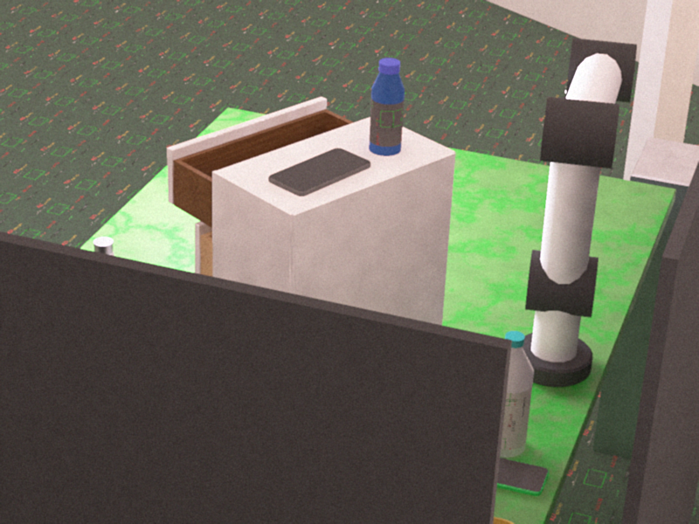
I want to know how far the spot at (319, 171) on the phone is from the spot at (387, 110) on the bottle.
14cm
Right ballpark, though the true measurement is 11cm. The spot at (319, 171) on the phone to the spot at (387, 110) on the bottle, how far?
11cm
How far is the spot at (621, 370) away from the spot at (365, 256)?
131cm
